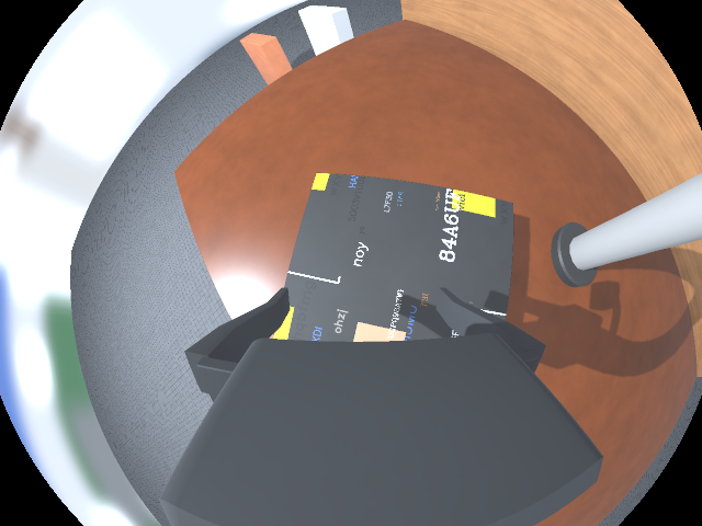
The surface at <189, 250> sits 130 cm from the camera.
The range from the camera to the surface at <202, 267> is 124 cm.
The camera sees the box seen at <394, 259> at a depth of 22 cm.
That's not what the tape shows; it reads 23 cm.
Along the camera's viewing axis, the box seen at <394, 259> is 23 cm out.
